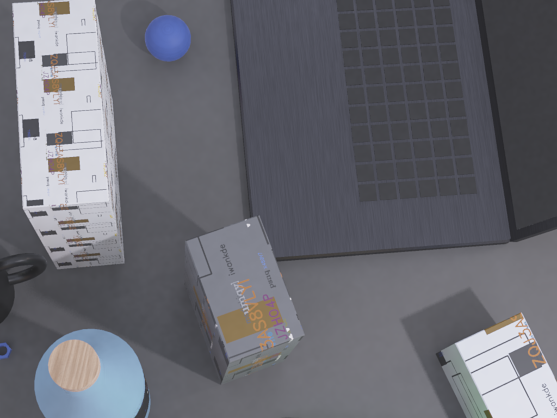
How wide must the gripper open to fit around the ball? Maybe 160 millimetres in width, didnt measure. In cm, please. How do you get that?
Depth ~ 99.7 cm
Endpoints: (144, 38), (190, 38)
Size in pixels = 190 - 144 = 46 px
Focal length ~ 1080 px
Real size = depth * size in pixels / focal length = 99.7 * 46 / 1080 = 4.2 cm
